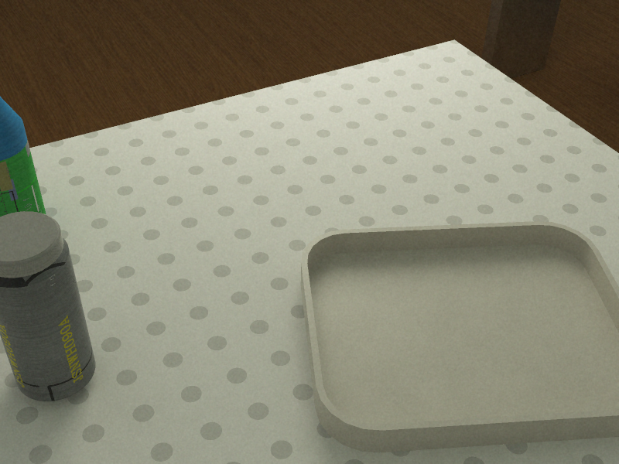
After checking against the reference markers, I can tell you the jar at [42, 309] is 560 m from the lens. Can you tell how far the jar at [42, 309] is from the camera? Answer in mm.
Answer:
Roughly 557 mm. The 560 m figure must have the wrong number or unit.
